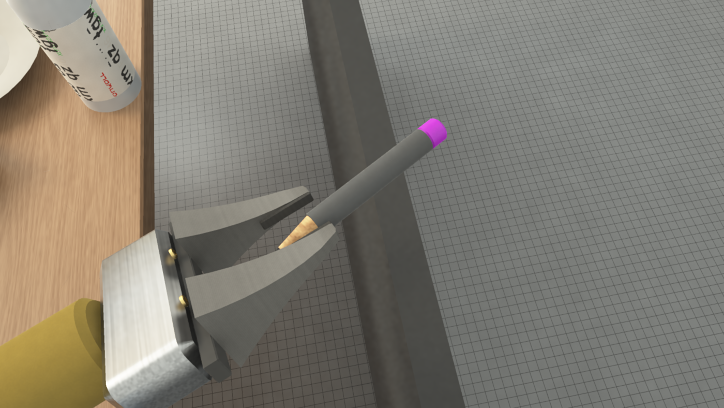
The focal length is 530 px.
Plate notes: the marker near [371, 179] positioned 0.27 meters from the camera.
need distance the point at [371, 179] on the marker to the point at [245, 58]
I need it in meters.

1.337

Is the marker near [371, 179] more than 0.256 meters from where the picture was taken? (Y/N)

Y

